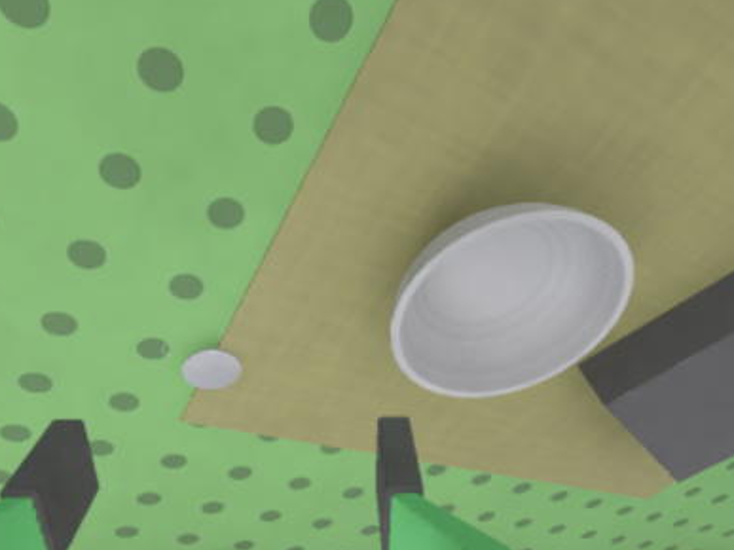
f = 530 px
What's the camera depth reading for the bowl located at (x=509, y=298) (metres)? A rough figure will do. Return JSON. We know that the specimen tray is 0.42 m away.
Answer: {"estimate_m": 0.22}
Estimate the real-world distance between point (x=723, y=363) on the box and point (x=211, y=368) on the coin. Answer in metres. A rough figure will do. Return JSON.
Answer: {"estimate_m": 0.22}
